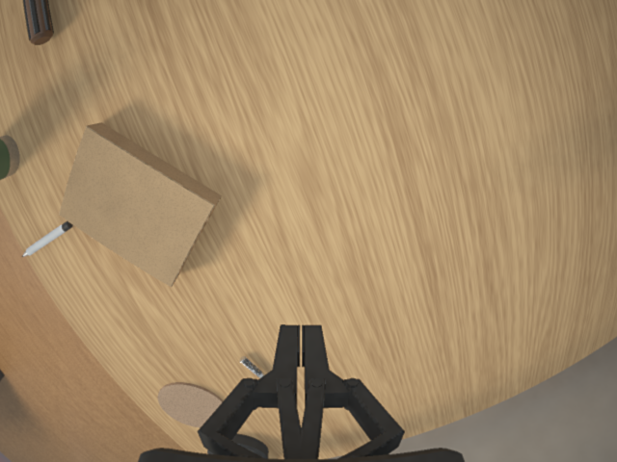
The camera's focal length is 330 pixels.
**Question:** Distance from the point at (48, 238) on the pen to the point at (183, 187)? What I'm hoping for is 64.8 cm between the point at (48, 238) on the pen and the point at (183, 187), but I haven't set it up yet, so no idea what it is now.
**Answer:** 18 cm.

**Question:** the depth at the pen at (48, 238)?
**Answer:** 27.2 cm.

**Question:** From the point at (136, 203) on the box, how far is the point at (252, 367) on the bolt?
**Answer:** 20.6 cm.

